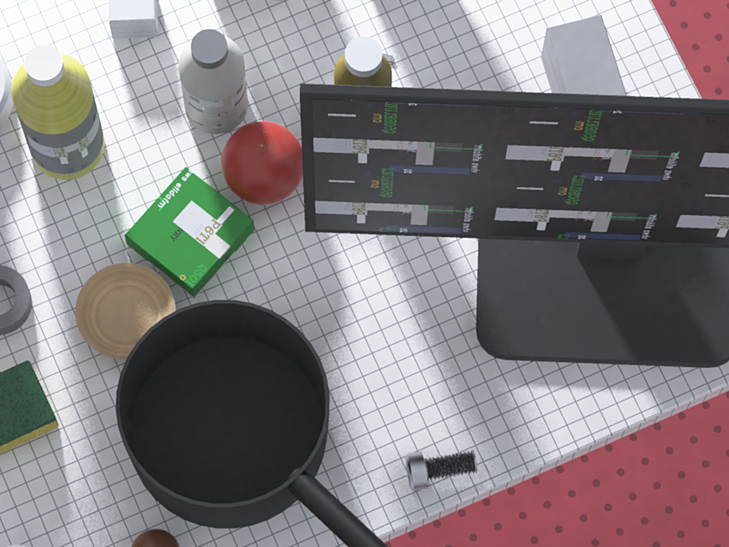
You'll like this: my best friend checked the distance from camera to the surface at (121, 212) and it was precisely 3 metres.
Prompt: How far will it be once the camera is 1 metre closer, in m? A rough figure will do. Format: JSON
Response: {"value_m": 2}

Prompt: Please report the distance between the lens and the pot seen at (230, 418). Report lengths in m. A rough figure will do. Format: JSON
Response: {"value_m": 2.9}

